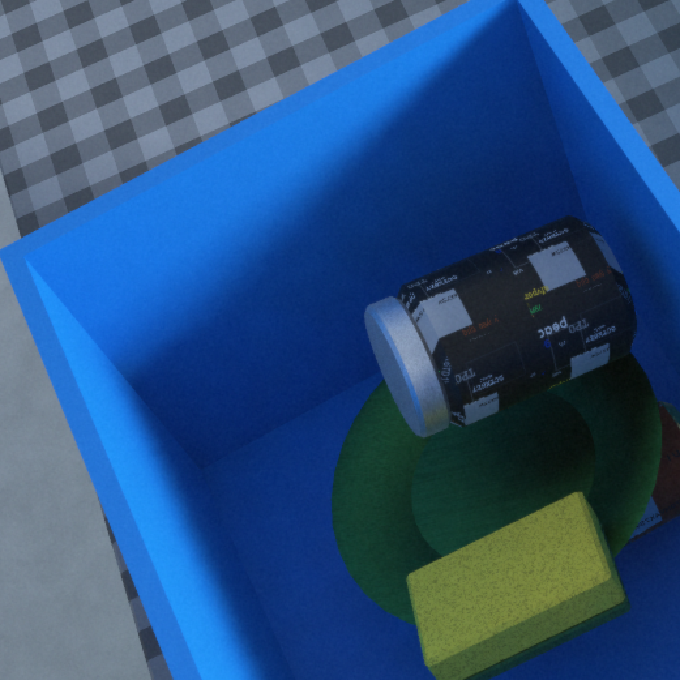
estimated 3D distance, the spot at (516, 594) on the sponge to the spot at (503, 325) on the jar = 11.6 centimeters
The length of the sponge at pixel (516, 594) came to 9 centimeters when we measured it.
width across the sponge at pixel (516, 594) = 5.9 centimeters
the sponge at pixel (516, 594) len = 9 centimeters
